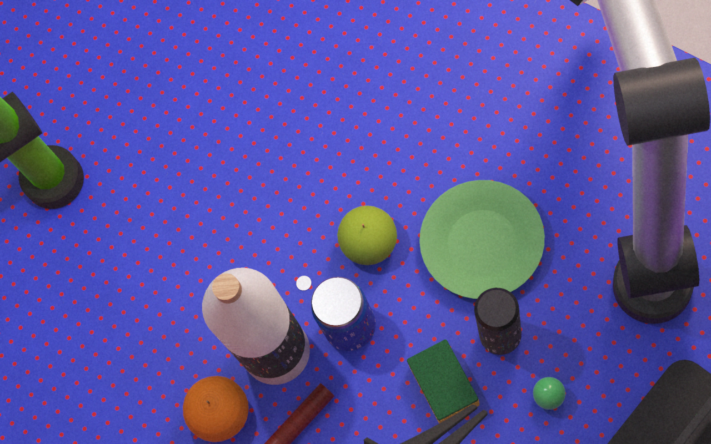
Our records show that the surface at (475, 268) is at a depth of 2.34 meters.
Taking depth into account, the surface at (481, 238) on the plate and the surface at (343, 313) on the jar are 0.29 meters apart.
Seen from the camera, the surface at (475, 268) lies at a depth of 2.34 meters.
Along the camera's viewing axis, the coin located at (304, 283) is 2.37 meters out.
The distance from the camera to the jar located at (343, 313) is 2.19 meters.
